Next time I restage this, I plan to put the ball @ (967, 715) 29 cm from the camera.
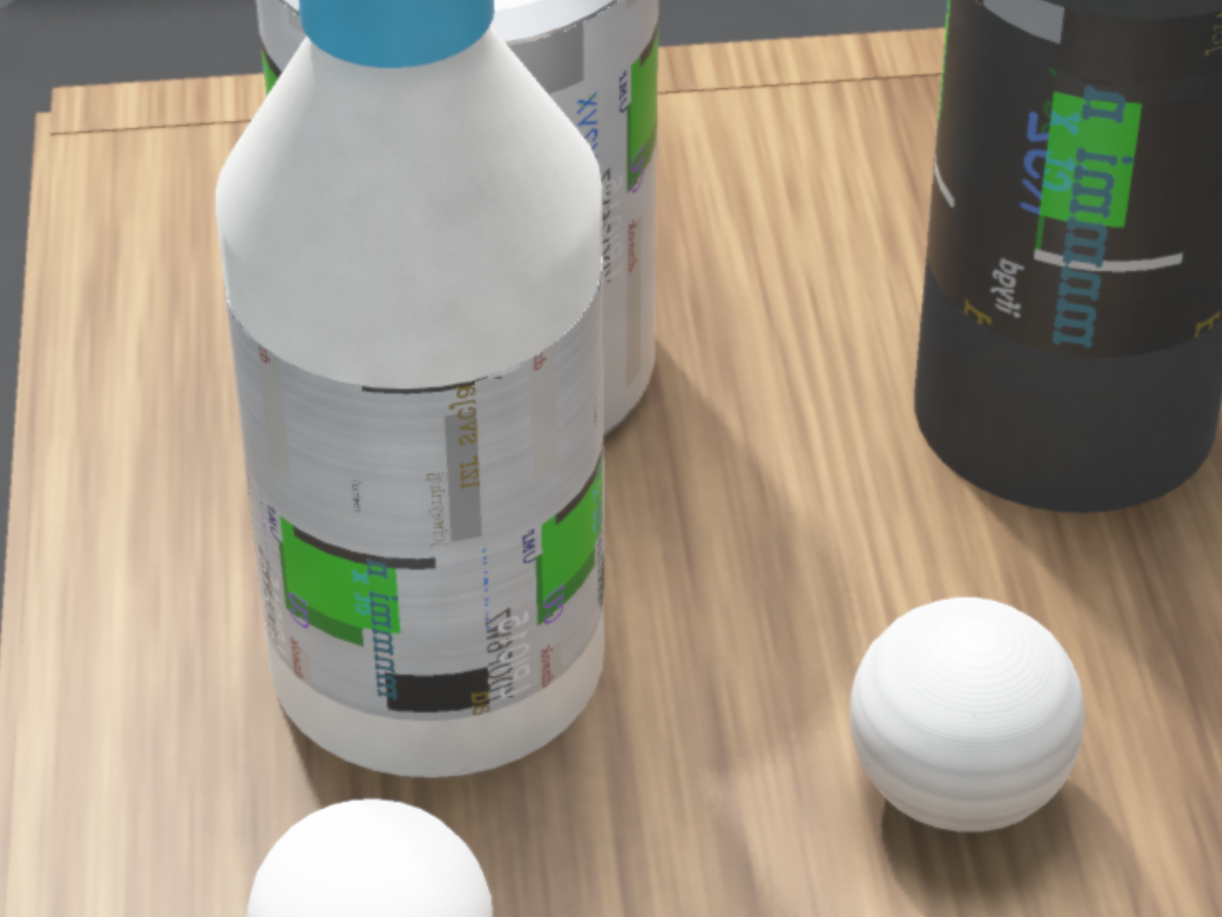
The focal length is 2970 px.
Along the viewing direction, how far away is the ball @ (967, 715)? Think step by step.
Actual span ≈ 3.9 cm
Endpoints: (862, 662), (1071, 767)
Span in pixels = sqrt((1071 - 862)^2 + (767 - 662)^2) = 234 px
Depth = focal length * actual span / span in pixels = 2970 * 3.9 / 234 = 49.5 cm
